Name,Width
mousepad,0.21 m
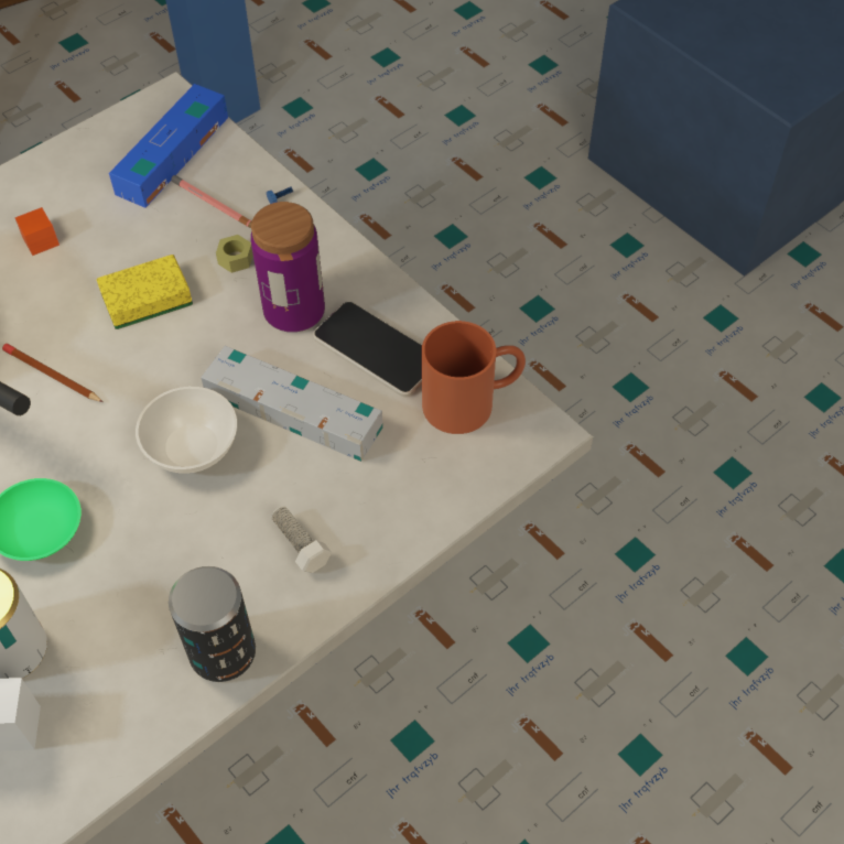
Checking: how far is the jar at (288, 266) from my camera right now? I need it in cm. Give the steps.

Real size ≈ 7.1 cm
Endpoints: (256, 271), (320, 262)
Size in the image = sqrt((320 - 256)^2 + (271 - 262)^2) = 65 px
Focal length ≈ 1260 px
Distance from the camera = focal length * real size / size in the image = 1260 * 7.1 / 65 = 137.6 cm
